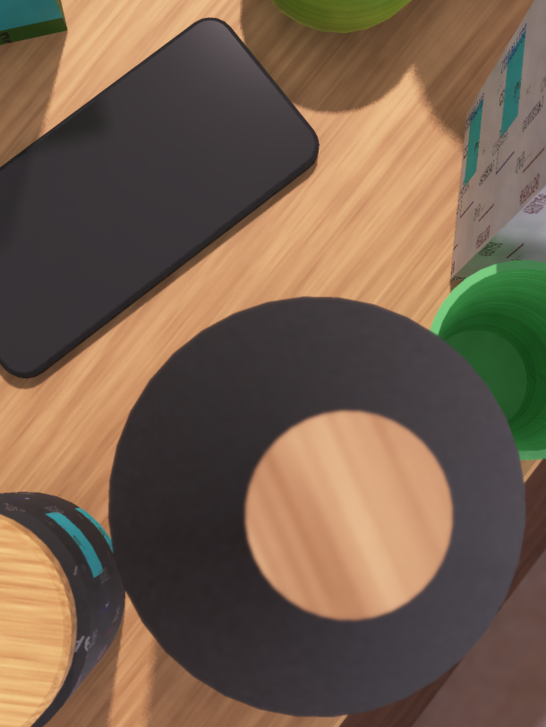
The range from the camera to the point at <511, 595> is 132.3 centimeters.
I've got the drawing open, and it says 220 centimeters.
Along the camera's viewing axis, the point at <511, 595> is 220 centimeters out.
